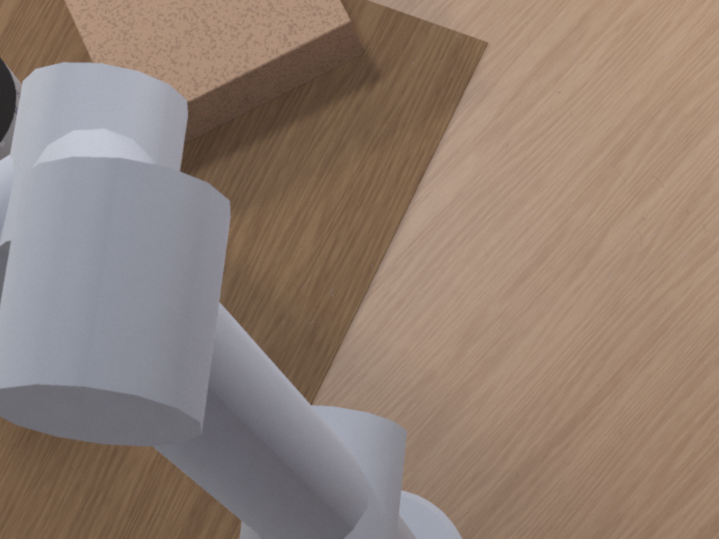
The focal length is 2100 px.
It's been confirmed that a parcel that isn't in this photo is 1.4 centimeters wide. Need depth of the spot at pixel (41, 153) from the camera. 97.4 centimeters
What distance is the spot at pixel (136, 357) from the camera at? 74.8 centimeters
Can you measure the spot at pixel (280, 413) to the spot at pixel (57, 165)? 17.7 centimeters
